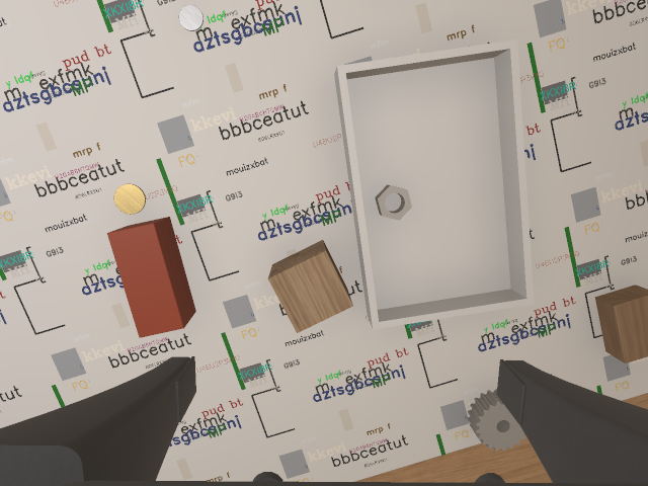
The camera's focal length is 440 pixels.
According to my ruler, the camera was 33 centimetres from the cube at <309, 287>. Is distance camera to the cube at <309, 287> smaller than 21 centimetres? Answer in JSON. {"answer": false}
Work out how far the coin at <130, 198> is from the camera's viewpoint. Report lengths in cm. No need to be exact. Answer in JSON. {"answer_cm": 36}
